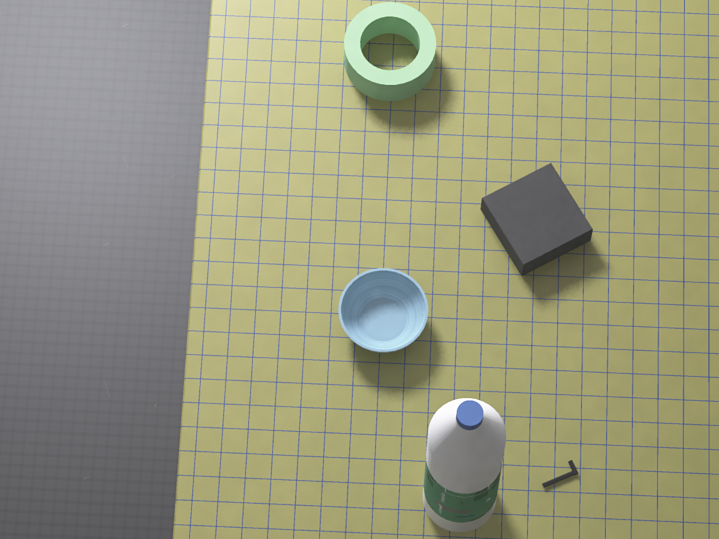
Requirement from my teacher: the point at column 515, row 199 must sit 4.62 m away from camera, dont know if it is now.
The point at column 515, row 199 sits 3.52 m from the camera.
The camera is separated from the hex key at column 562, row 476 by 3.42 m.
